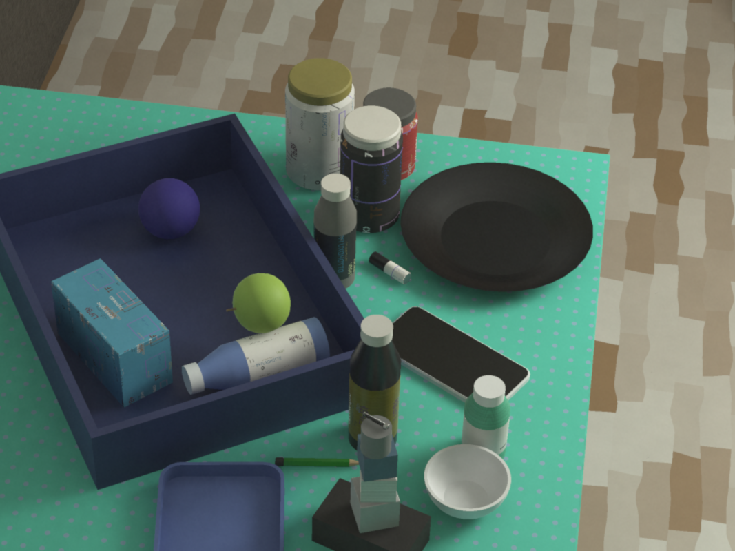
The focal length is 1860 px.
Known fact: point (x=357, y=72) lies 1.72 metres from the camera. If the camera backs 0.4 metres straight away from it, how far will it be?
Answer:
2.12 metres
